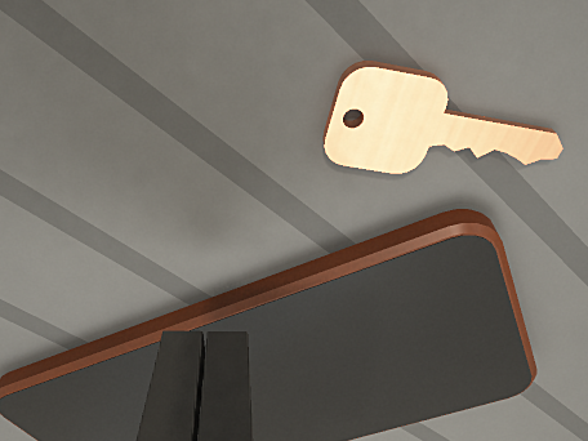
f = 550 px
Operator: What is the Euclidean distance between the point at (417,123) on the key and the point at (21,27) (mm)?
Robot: 73
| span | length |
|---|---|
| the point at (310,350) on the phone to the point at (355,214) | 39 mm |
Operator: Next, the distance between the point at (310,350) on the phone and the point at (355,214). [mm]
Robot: 39
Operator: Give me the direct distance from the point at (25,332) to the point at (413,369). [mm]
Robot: 105
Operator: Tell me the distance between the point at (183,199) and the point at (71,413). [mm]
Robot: 79
